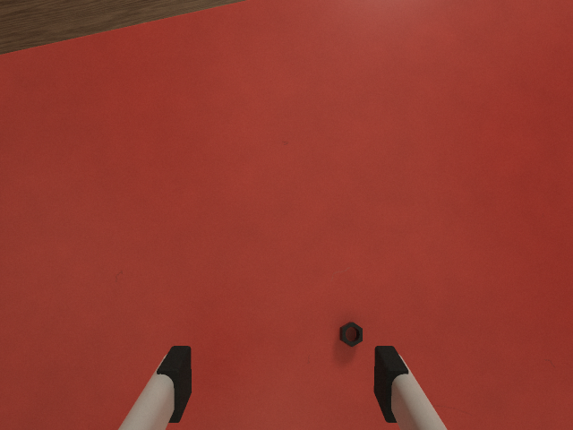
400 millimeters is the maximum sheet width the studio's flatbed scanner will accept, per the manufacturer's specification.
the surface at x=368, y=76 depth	326 millimeters.
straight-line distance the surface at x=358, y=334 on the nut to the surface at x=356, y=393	35 millimeters.
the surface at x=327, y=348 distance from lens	281 millimeters.
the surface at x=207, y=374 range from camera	267 millimeters.
